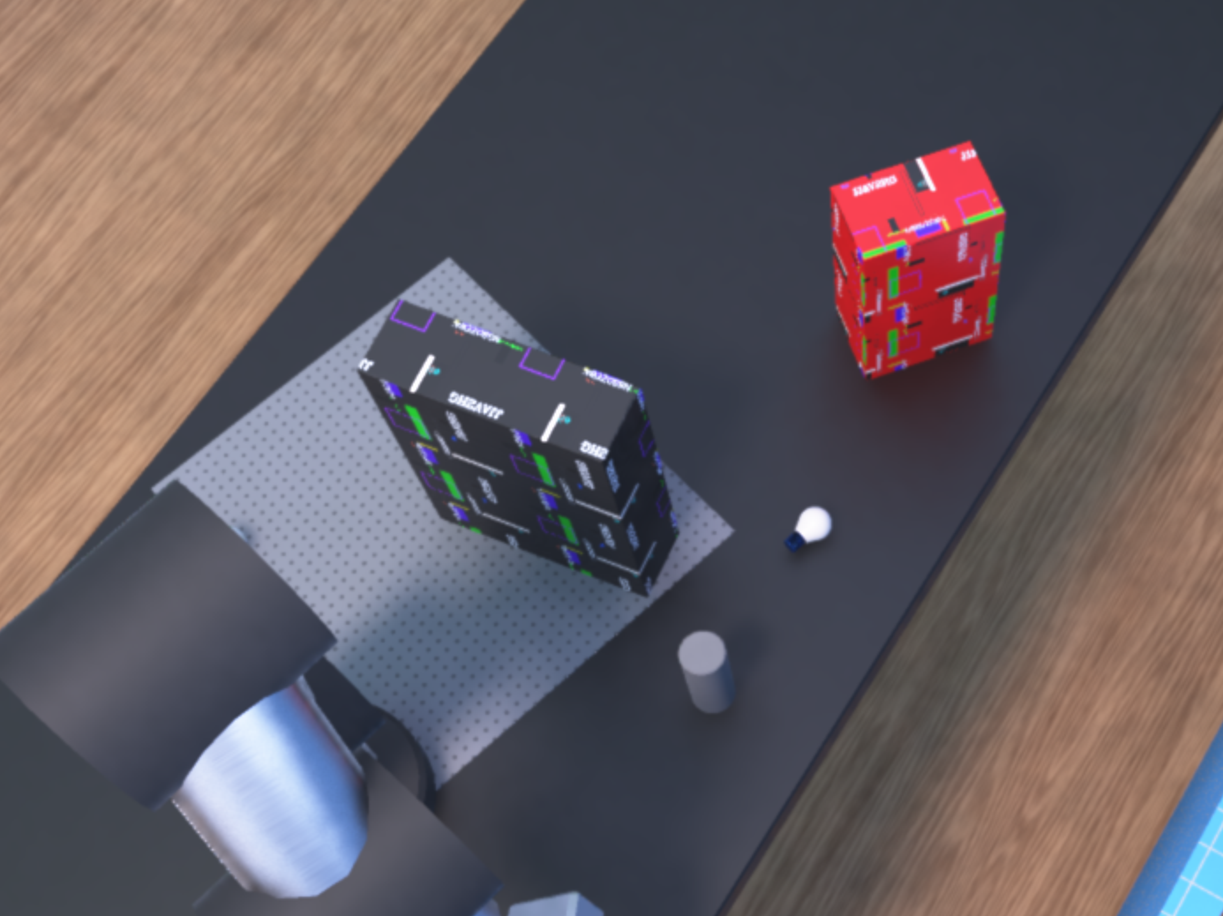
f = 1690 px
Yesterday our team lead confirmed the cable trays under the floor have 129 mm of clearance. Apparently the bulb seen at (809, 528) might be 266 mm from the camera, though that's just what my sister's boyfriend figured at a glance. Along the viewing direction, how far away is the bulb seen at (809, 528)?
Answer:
about 1222 mm
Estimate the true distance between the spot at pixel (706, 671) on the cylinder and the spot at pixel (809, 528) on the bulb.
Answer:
about 158 mm
